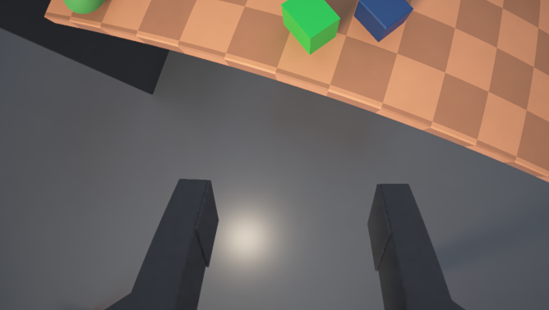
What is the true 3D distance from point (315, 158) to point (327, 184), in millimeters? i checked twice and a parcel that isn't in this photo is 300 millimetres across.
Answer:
Close to 108 millimetres.
